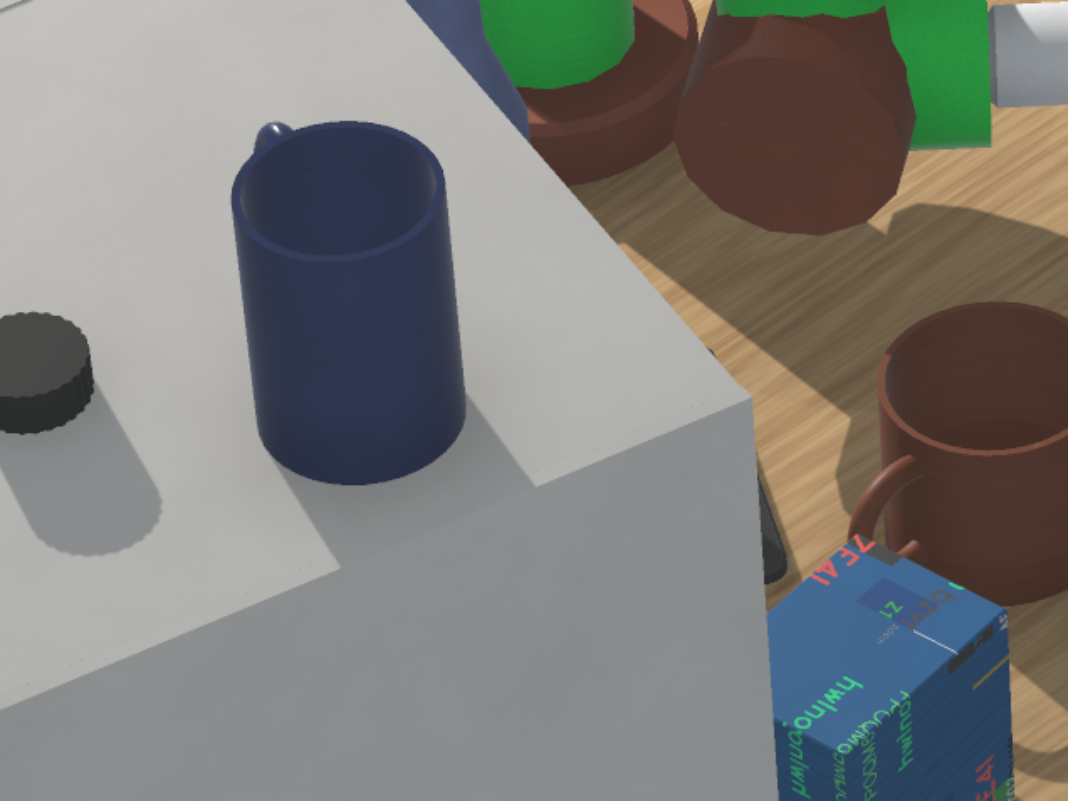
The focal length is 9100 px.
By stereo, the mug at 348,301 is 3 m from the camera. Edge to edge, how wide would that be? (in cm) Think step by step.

Depth ≈ 300.0 cm (from the question)
Endpoints: (244, 310), (453, 290)
Size in the image = √((453 − 244)² + (310 − 290)²) = 210 px
True size = depth × size in the image ÷ focal length = 300.0 × 210 ÷ 9100 = 6.9 cm
